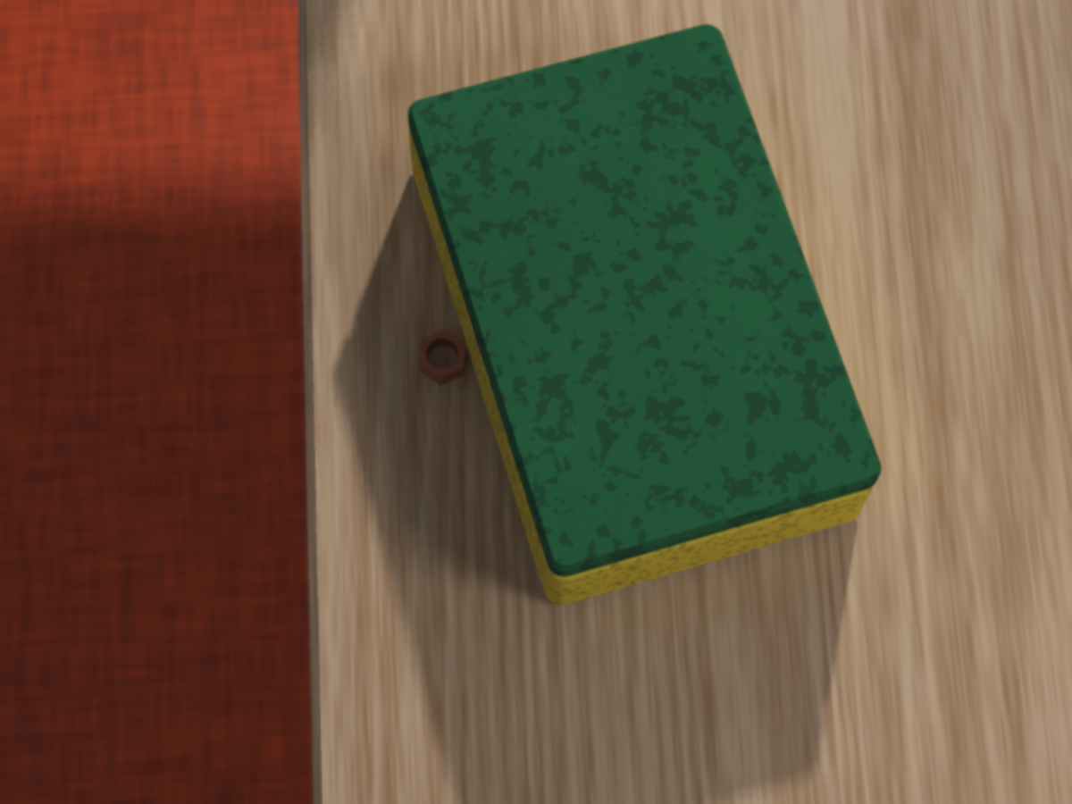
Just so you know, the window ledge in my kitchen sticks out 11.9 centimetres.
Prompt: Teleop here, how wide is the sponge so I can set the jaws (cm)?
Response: 7.1 centimetres

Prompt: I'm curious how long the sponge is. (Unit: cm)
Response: 10.9 centimetres

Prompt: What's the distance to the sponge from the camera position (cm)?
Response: 46.7 centimetres

